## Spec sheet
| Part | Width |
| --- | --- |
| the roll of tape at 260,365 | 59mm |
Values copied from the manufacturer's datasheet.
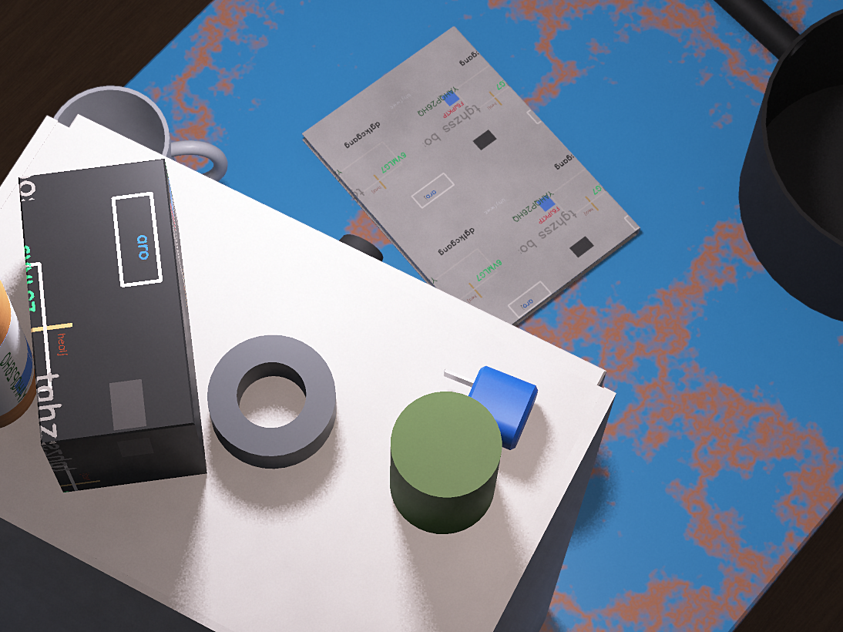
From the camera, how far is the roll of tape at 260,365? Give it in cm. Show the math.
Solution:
Real span = 5.9 cm (as stated)
Opposite edges: (207, 401), (335, 401)
Apparent span = 335 − 207 = 128 px
Focal length ≈ 2120 px
Depth = focal length × real span ÷ apparent span = 2120 × 5.9 ÷ 128 = 97.7 cm
